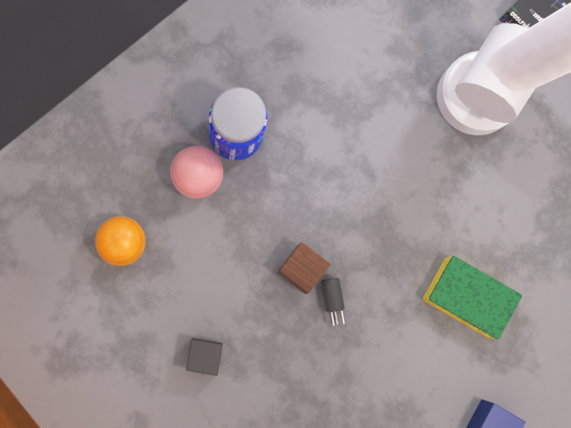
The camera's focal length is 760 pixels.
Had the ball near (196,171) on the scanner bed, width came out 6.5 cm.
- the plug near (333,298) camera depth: 95.5 cm
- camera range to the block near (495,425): 92.5 cm
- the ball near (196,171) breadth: 6.5 cm
